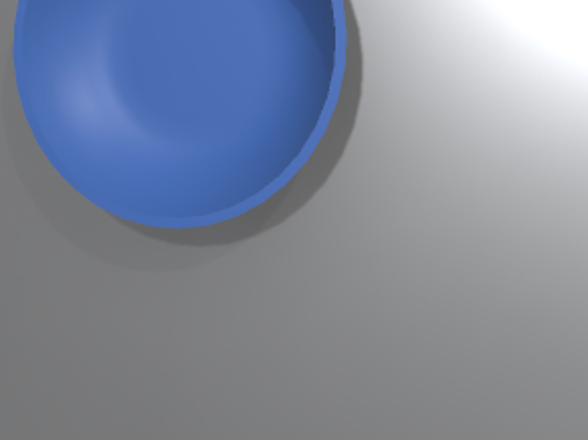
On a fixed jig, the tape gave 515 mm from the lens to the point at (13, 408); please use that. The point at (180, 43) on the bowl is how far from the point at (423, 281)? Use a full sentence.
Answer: In the real scene, the point at (180, 43) on the bowl and the point at (423, 281) are separated by 137 mm, point to point.
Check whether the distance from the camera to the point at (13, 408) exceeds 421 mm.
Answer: yep
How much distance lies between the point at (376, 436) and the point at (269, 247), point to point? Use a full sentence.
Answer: The point at (376, 436) and the point at (269, 247) are 87 mm apart.
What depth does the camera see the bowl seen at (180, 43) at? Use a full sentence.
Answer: The depth of the bowl seen at (180, 43) is 467 mm.
